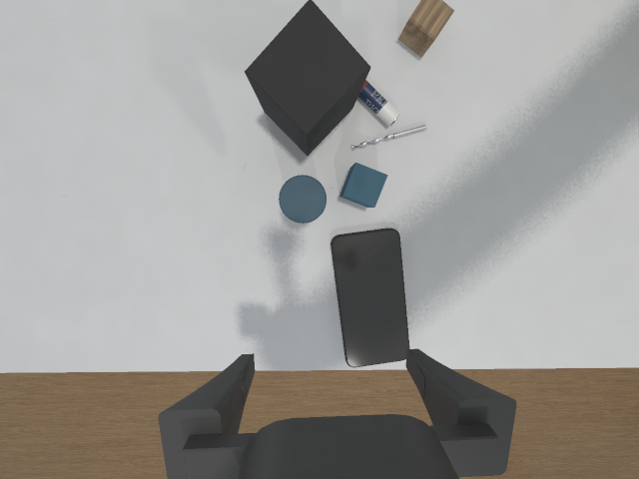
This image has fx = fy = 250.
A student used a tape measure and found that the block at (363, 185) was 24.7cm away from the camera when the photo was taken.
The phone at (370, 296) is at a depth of 29cm.
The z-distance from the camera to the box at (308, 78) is 18.5cm.
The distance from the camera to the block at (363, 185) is 24.7cm.
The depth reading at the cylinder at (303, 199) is 18.6cm.
